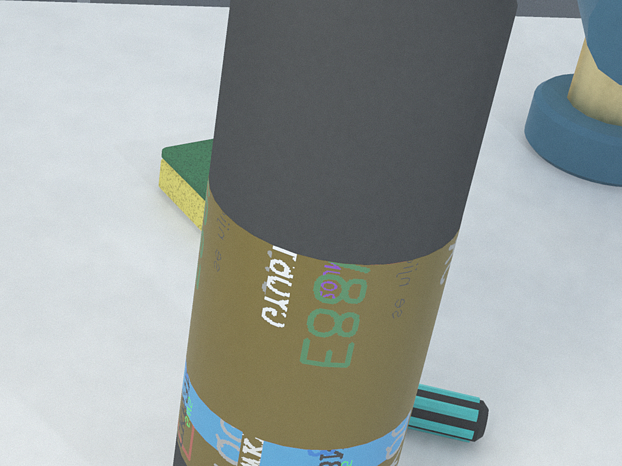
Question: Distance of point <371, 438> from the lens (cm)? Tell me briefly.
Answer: Point <371, 438> sits about 42.2 cm away.

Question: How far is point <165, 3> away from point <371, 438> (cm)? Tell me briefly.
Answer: My estimate is 250.5 cm.

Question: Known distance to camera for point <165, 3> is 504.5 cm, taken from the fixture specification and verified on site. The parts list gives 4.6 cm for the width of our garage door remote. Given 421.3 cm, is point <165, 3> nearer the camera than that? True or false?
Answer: False.

